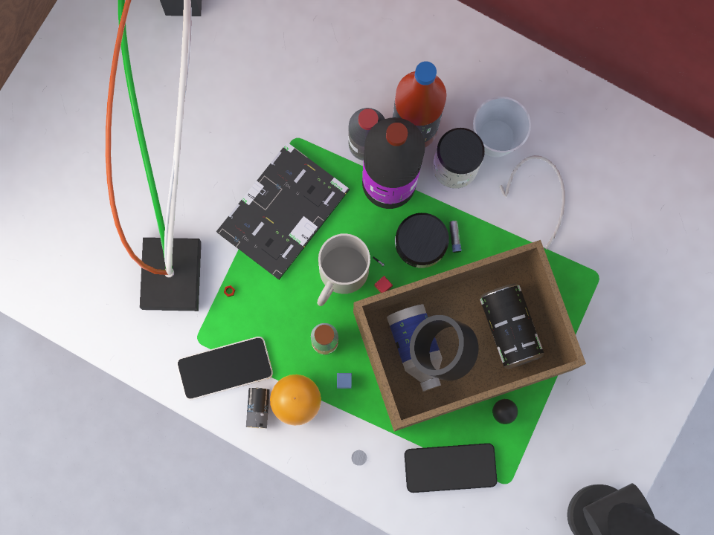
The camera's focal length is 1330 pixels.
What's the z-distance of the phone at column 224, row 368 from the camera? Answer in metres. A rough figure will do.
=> about 2.1m
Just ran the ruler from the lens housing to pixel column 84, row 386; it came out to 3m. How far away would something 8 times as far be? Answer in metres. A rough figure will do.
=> 24m
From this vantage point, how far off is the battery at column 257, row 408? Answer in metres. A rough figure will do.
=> about 2m
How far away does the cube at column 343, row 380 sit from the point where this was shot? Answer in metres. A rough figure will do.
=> about 2.1m
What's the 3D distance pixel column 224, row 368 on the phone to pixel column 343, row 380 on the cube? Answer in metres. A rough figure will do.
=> about 0.2m
